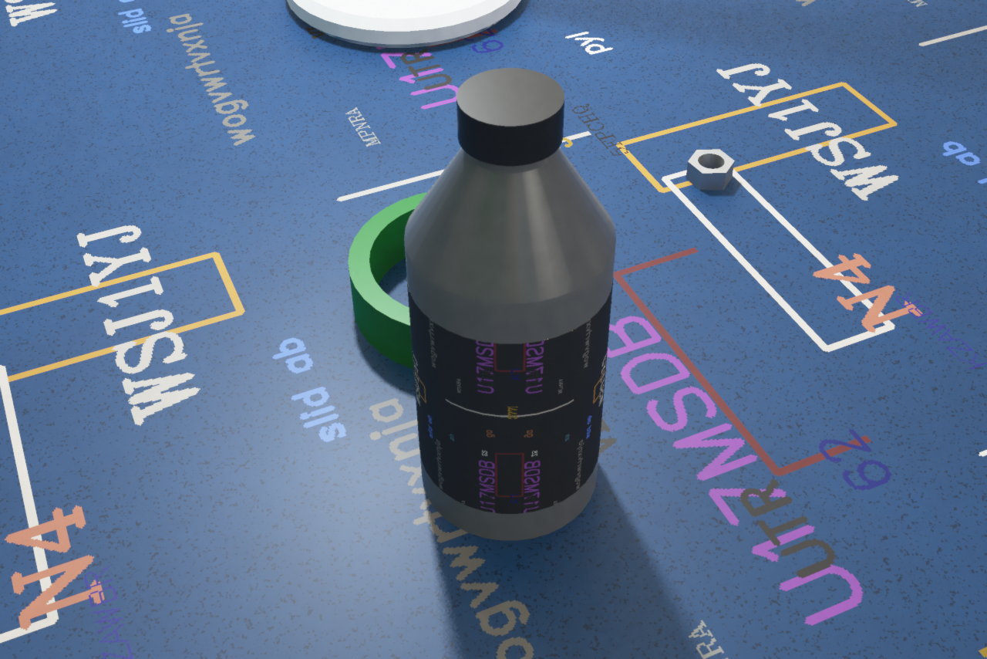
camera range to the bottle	34.1 cm.
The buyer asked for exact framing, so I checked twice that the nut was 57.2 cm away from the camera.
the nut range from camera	57.2 cm.
